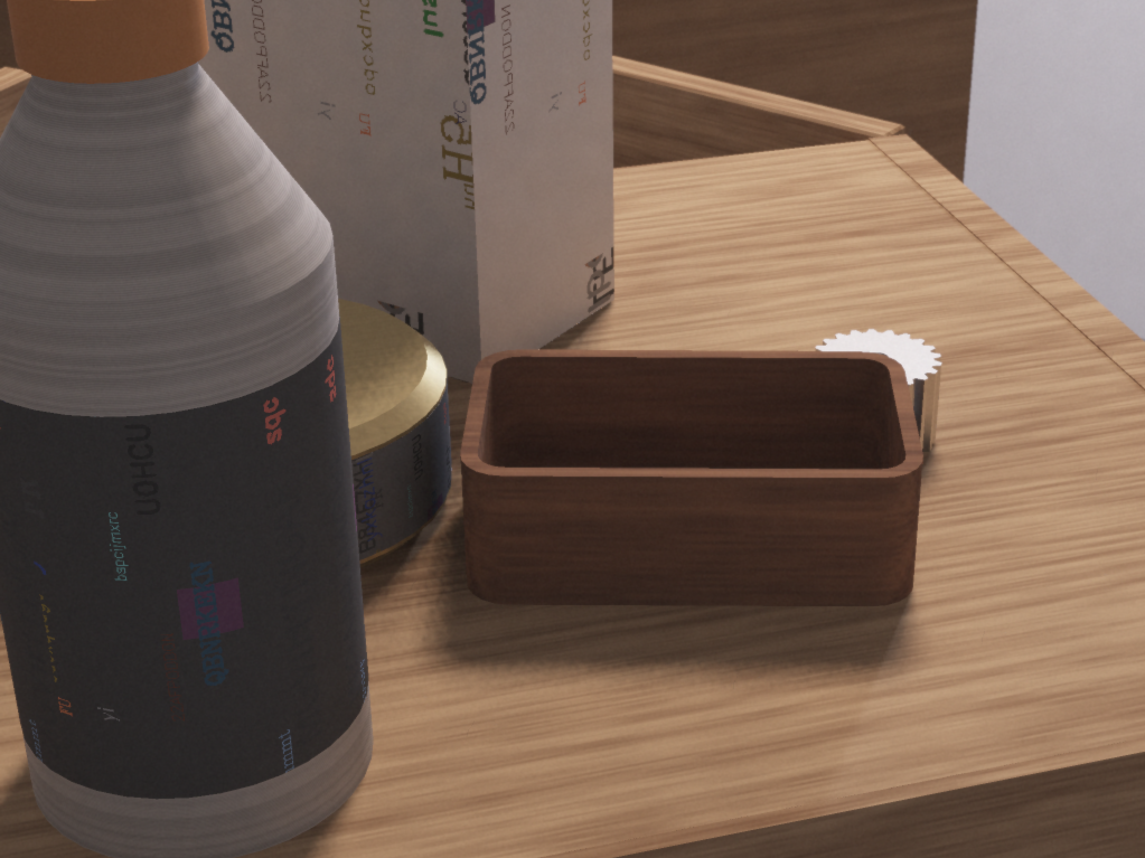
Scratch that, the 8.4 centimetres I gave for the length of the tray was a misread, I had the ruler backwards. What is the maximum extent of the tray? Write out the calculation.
Depth ≈ 43.9 cm
Endpoints: (461, 476), (920, 479)
Size in pixels = √((920 − 461)² + (479 − 476)²) = 459 px
Focal length ≈ 2100 px
Real size = depth × size in pixels ÷ focal length = 43.9 × 459 ÷ 2100 = 9.6 cm
